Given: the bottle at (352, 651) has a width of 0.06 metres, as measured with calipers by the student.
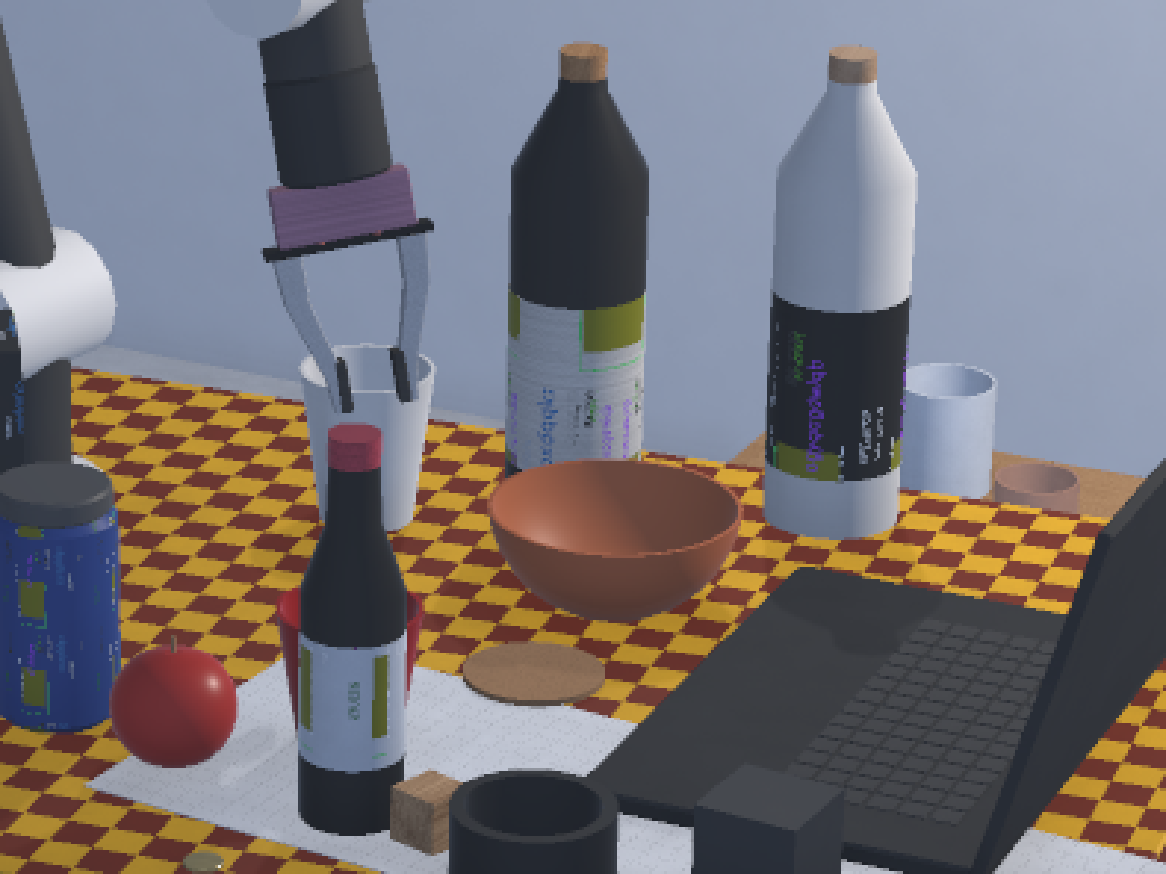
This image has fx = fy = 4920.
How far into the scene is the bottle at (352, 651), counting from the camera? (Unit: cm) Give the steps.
True size = 6.0 cm, as given
Opposite edges: (299, 628), (405, 628)
Apparent size = 405 - 299 = 106 px
Depth = focal length * true size / apparent size = 4920 * 6.0 / 106 = 278.5 cm
